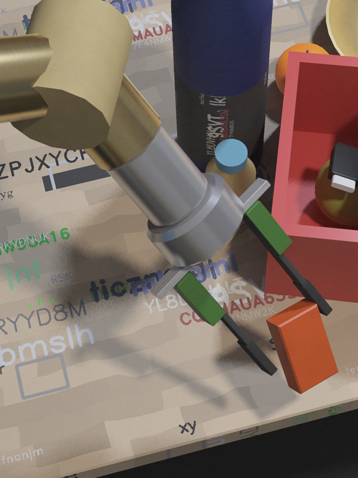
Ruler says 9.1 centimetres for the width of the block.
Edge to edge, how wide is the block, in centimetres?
9.1
